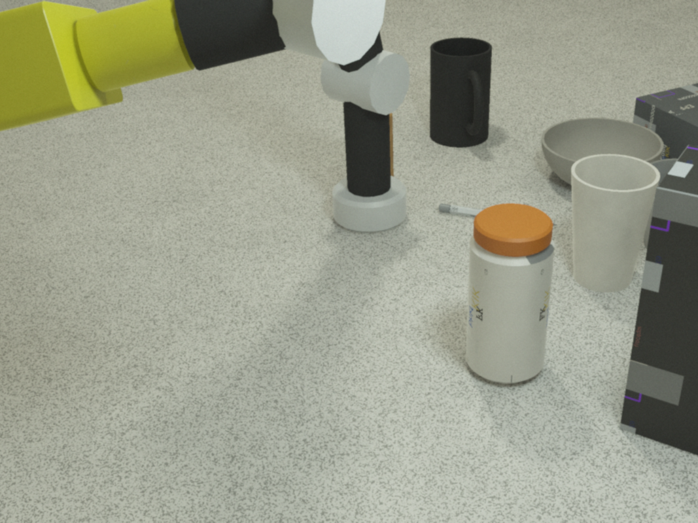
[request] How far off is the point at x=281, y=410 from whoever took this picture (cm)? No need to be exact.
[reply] Approx. 68 cm
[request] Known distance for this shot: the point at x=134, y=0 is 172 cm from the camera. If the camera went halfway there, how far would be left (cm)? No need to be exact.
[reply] 86 cm
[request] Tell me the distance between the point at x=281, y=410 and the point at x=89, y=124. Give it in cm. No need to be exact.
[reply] Approx. 66 cm
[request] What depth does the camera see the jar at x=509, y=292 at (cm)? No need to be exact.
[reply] Approx. 65 cm
